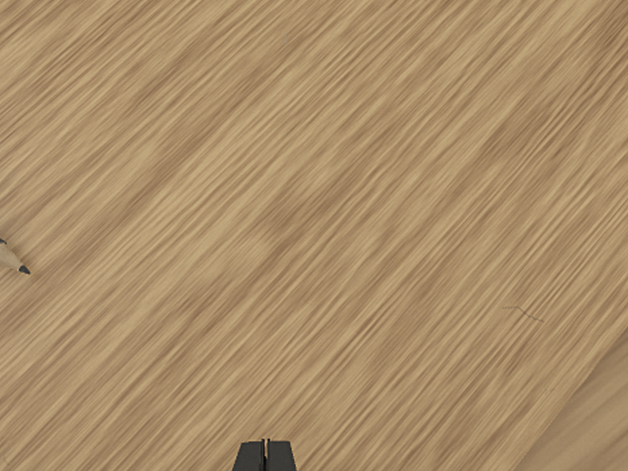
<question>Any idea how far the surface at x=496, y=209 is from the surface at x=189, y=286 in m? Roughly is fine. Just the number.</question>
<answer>0.1</answer>
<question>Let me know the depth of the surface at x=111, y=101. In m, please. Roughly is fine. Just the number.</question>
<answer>0.2</answer>
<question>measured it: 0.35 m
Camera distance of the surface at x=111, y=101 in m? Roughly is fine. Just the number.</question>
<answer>0.35</answer>
